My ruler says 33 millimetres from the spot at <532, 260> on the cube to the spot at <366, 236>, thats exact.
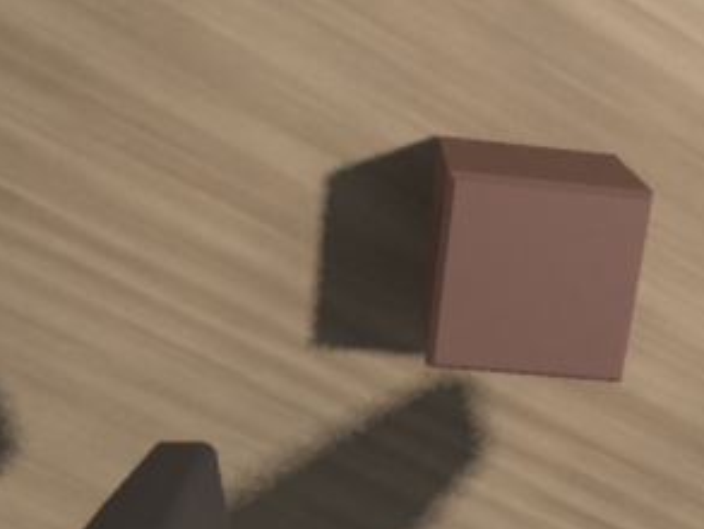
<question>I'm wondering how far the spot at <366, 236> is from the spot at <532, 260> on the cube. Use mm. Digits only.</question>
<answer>33</answer>
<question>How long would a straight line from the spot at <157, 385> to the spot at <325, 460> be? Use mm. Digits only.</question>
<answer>27</answer>
